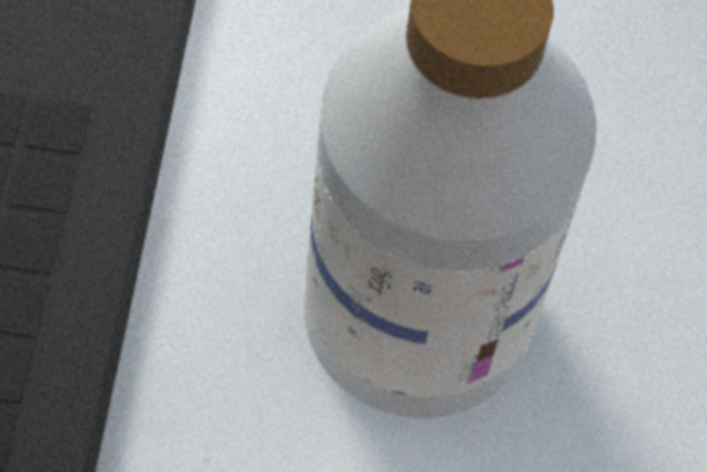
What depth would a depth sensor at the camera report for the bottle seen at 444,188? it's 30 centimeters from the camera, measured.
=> 30 centimeters
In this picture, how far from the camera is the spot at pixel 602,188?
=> 39.9 centimeters
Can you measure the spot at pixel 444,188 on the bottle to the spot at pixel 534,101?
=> 2 centimeters
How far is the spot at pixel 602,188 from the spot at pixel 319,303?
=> 7.6 centimeters
